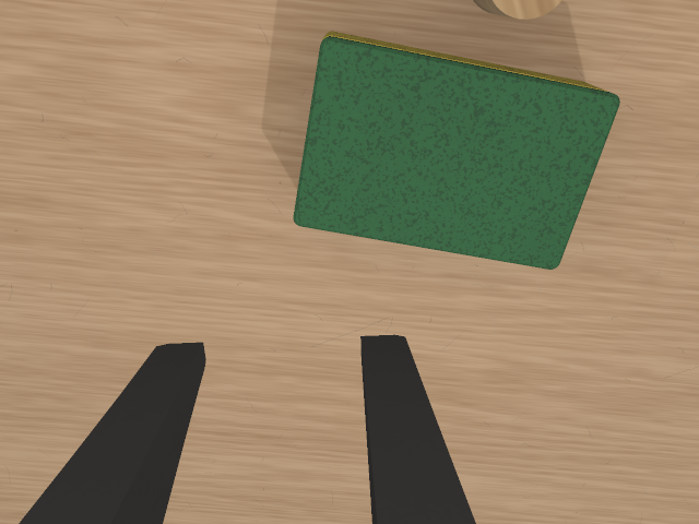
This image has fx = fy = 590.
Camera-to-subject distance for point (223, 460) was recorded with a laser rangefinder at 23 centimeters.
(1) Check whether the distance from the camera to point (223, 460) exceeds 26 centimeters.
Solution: No
